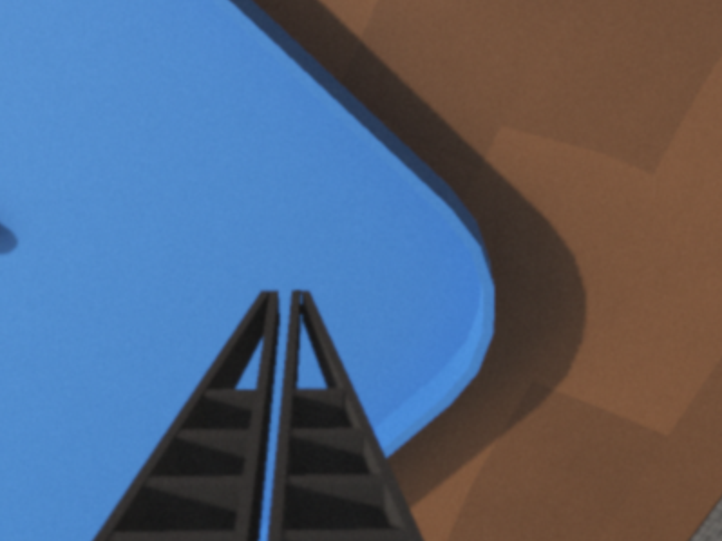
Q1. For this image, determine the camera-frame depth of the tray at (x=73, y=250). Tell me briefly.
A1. 0.245 metres.

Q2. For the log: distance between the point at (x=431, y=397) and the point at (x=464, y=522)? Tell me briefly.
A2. About 0.056 metres, straight-line.

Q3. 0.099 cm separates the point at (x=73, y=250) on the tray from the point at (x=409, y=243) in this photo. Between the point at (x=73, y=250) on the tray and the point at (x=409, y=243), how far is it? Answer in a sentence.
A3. That 0.099 cm doesn't fit this picture. I'd estimate 0.099 metres.

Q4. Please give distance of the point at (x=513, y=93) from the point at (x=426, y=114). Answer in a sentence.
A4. They're about 0.023 metres apart.

